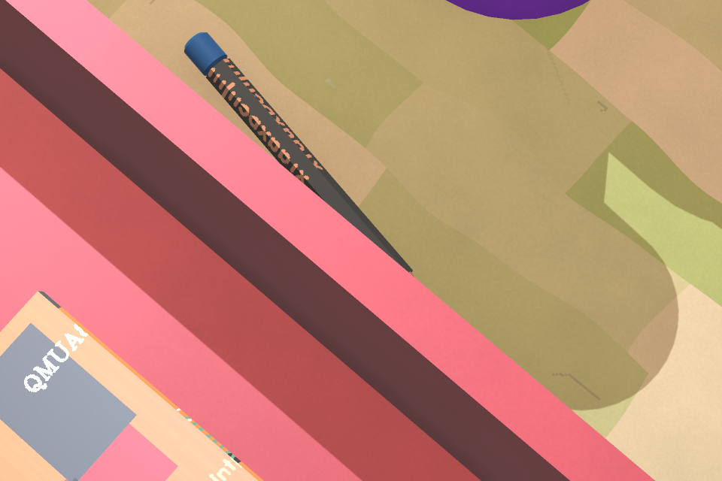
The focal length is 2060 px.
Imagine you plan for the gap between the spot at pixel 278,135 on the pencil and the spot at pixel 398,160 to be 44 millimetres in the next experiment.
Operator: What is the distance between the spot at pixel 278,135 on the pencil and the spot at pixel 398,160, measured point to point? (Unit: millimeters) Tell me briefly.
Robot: Roughly 33 millimetres.
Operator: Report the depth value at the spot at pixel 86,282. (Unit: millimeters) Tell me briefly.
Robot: Maybe 546 millimetres.
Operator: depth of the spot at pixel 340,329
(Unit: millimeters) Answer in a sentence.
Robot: It's 488 millimetres away.
